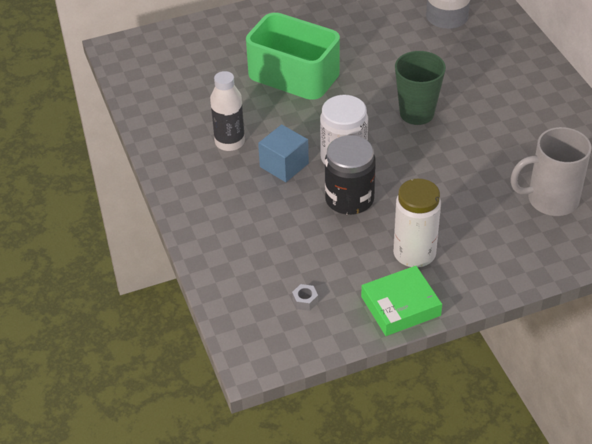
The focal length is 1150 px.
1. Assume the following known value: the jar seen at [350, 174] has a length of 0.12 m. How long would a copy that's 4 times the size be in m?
0.48 m
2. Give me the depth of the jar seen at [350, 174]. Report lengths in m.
1.69 m
